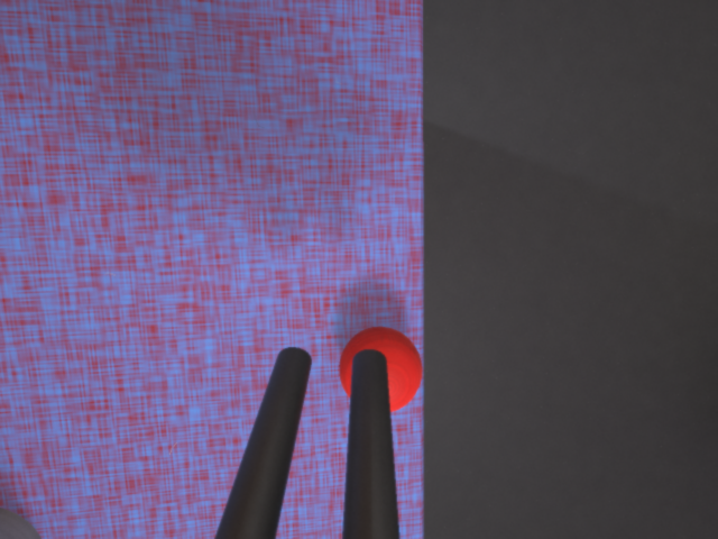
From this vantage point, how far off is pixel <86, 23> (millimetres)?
It's 145 millimeters away.

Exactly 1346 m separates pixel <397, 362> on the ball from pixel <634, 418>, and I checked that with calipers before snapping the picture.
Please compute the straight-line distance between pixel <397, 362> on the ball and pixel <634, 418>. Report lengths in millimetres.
I think there's been a mix-up: it looks like 1346 millimeters, not 1346 m.

